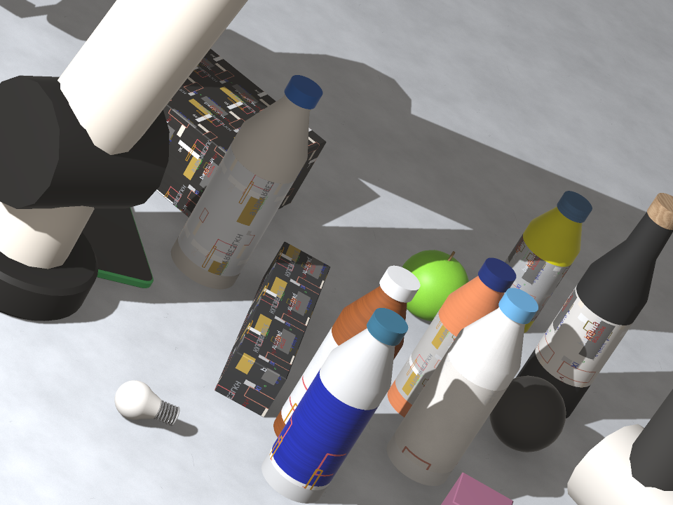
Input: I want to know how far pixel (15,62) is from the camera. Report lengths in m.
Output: Depth: 2.75 m.
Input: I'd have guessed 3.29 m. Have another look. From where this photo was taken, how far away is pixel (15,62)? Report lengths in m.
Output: Roughly 2.75 m from the viewpoint.
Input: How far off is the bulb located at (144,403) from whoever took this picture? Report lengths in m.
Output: Somewhere near 2.38 m.
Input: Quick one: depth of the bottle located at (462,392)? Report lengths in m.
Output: 2.47 m from the camera.
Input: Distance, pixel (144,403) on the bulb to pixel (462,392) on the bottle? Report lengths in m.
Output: It comes to 0.27 m.
